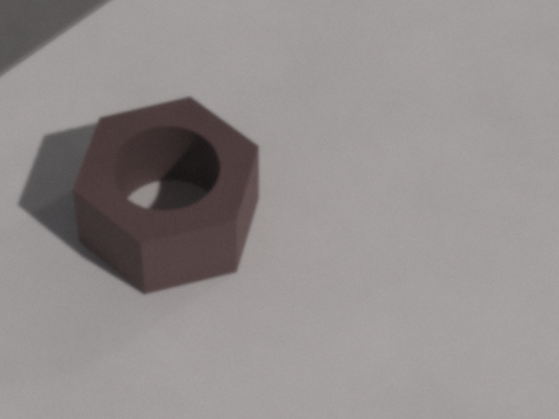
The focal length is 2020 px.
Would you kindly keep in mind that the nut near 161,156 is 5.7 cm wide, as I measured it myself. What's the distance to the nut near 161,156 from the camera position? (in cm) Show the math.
True size ≈ 5.7 cm, as given
Edges: (76, 216), (259, 174)
Size in the image = √((259 - 76)² + (216 - 174)²) = 188 px
Distance from the camera = focal length · true size / size in the image = 2020 · 5.7 / 188 = 61.2 cm
